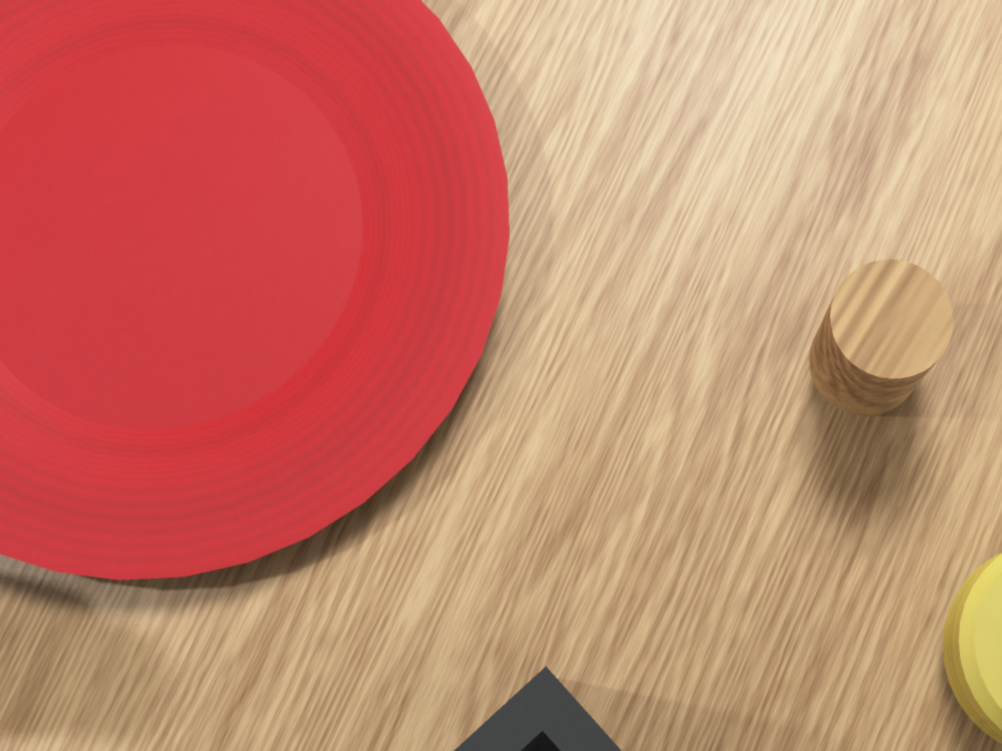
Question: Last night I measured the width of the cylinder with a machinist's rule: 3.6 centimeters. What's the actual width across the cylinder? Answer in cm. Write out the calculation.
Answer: True size = 3.6 cm (your figure)
No estimate is needed, so the answer is 3.6 cm.
